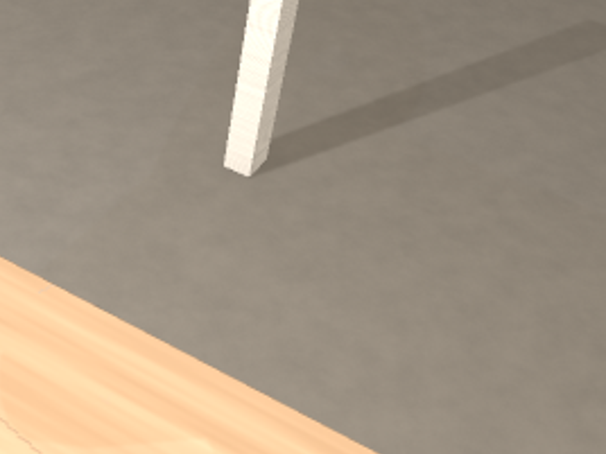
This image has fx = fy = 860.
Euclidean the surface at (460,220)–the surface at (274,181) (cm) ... 37
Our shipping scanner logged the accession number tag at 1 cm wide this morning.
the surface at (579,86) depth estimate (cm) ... 229
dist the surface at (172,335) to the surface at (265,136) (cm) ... 52
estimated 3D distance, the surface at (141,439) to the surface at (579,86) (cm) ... 226
